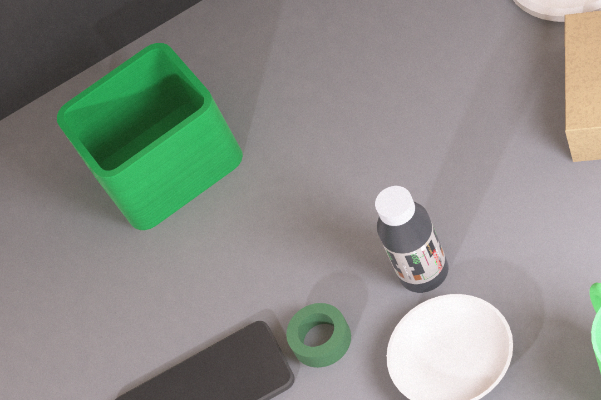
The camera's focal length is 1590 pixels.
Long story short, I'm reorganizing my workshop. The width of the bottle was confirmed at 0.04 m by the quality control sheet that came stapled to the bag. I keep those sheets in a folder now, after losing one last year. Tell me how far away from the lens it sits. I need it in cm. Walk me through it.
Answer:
Real size ≈ 4.0 cm (as stated)
Edge pixels: (385, 249), (433, 228)
Size in the image = √((433 − 385)² + (249 − 228)²) = 52 px
Depth = focal length × real size ÷ size in the image = 1590 × 4.0 ÷ 52 = 122.3 cm
